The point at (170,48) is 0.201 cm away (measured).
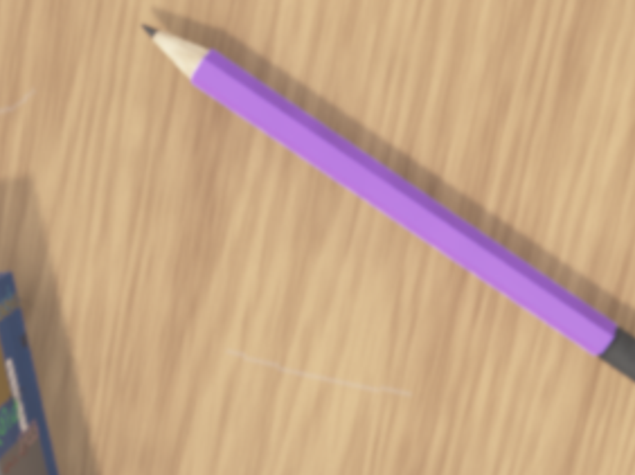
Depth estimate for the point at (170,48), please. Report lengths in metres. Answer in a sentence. 0.201 cm can't be right. It looks like about 0.201 m.
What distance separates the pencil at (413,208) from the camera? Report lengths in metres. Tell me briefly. About 0.201 m.
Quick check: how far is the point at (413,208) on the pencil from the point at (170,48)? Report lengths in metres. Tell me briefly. Around 0.054 m.
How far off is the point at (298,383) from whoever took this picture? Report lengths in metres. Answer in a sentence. The depth is 0.218 m.
